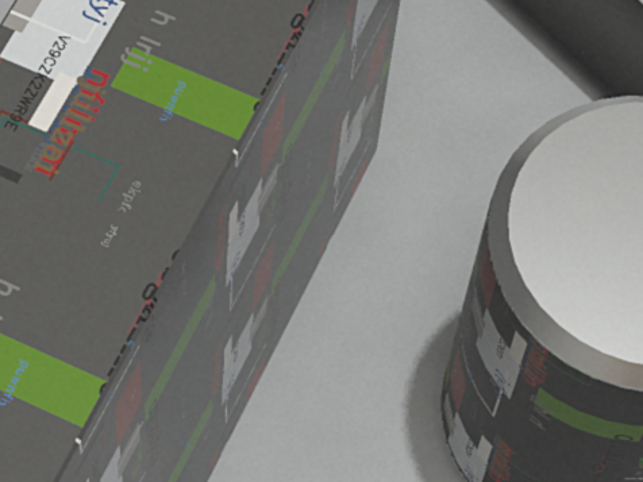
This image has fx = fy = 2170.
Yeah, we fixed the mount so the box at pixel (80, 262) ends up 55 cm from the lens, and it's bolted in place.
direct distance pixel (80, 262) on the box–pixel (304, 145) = 12.8 cm
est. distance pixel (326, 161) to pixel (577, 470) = 12.8 cm
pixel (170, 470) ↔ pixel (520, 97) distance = 23.5 cm
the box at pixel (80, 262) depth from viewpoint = 55 cm
